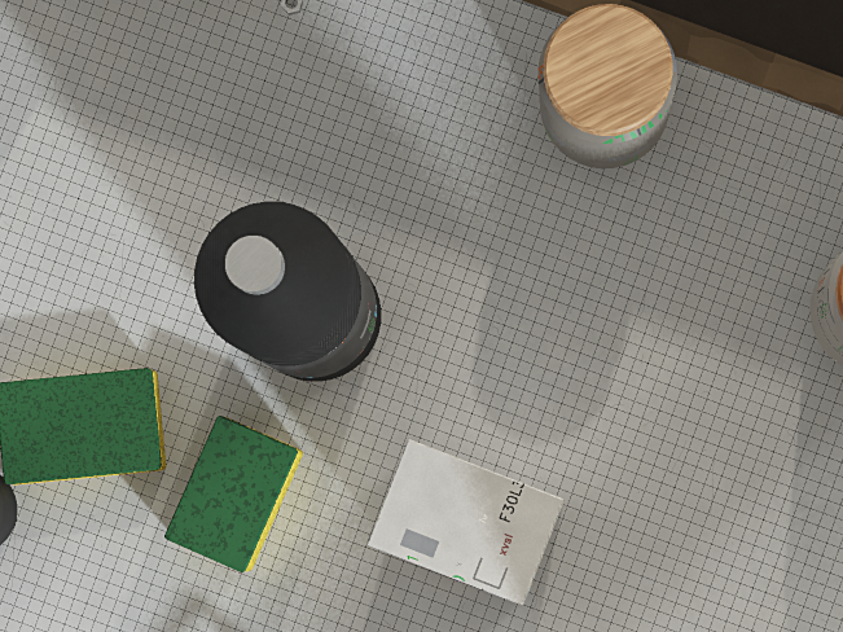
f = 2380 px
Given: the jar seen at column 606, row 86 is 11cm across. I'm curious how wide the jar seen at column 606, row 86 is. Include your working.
True span ≈ 11.0 cm (your figure)
There's nothing to calculate: the width is 11.0 cm.
